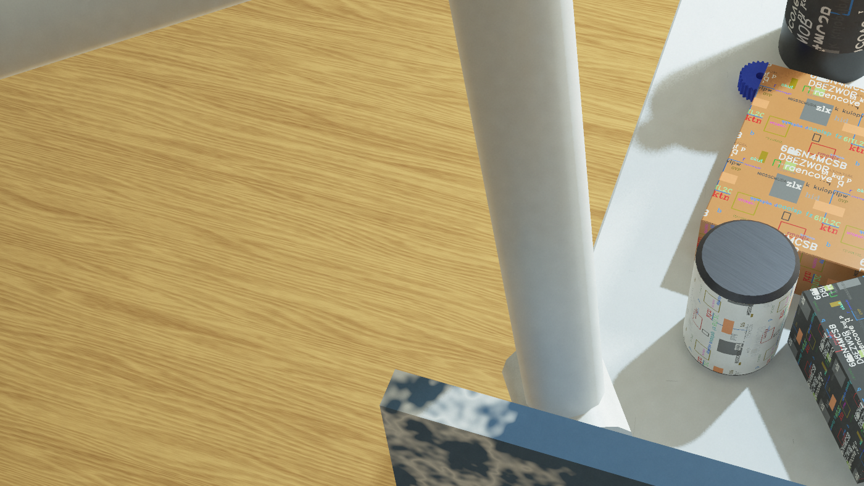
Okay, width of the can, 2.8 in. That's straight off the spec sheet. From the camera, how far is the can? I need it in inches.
35.8 in
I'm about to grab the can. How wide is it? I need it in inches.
2.8 in
